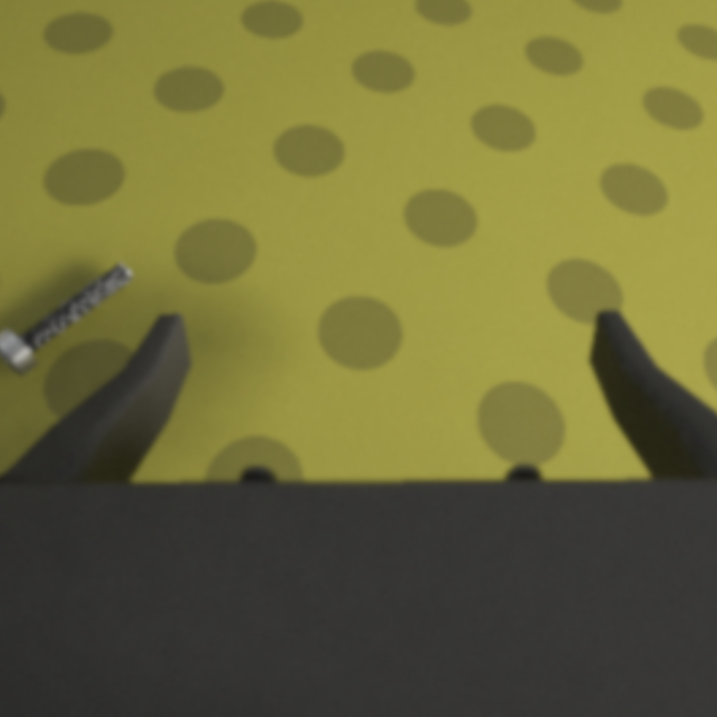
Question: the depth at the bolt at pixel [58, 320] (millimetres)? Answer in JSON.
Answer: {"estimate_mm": 179}

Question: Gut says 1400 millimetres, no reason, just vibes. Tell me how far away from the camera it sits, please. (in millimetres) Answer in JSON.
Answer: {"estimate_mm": 179}

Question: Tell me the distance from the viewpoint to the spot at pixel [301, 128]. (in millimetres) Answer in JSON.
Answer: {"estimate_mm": 226}

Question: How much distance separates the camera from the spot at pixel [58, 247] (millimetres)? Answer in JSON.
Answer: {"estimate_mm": 198}

